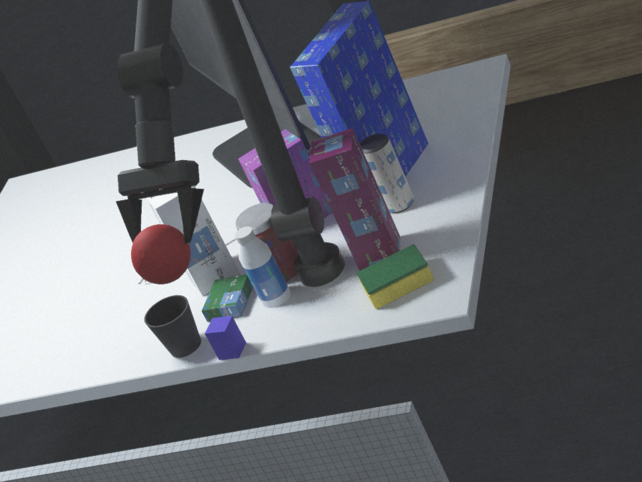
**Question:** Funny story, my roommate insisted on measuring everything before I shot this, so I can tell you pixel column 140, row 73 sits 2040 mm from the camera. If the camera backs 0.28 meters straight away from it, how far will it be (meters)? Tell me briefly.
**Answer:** Going by the figure you gave, it's 2.32 meters.

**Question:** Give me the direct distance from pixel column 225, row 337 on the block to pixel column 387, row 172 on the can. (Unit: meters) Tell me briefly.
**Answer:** 0.4 meters

